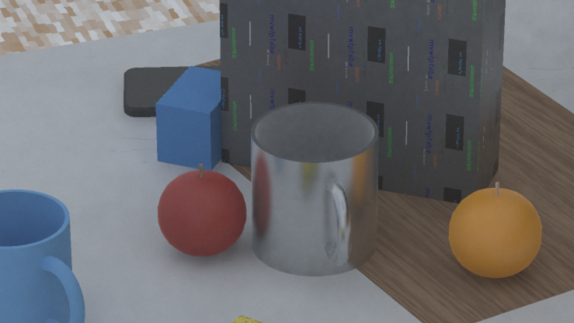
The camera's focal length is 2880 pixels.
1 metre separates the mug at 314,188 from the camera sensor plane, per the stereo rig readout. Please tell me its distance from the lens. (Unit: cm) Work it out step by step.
Depth ~ 100.0 cm (from the question)
So the depth is 100.0 cm.
